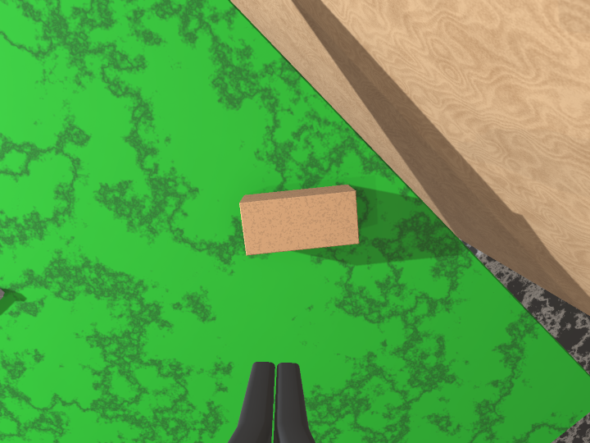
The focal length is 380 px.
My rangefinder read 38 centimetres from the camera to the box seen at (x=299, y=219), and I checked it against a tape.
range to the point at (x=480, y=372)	48.3 centimetres
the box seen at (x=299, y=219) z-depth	38 centimetres
